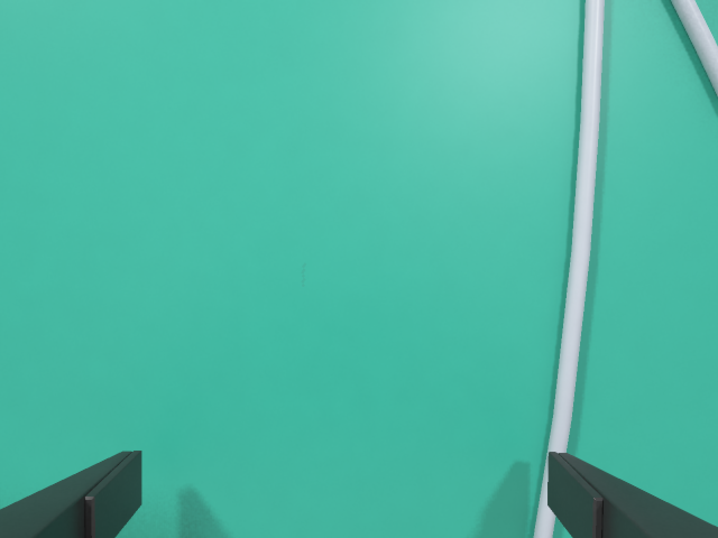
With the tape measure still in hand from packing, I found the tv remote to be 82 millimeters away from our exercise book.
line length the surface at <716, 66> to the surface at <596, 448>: 111 millimeters
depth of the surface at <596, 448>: 168 millimeters
